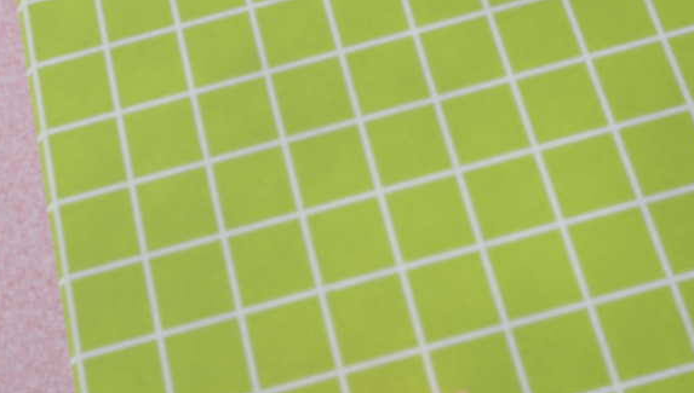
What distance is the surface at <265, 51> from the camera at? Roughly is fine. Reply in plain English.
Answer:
Maybe 15 centimetres.
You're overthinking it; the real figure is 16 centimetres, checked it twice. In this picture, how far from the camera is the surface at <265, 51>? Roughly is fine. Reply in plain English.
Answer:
The answer is 16 centimetres.
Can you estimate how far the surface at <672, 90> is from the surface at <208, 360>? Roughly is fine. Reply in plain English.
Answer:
10 centimetres
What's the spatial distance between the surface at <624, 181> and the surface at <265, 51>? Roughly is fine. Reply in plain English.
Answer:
It comes to 7 centimetres.
